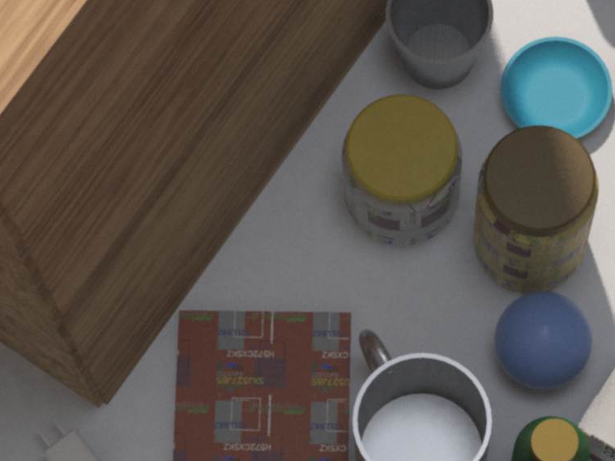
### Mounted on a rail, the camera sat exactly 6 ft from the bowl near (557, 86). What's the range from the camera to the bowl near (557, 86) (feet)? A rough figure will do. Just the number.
6

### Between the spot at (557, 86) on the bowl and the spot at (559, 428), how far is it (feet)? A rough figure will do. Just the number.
1

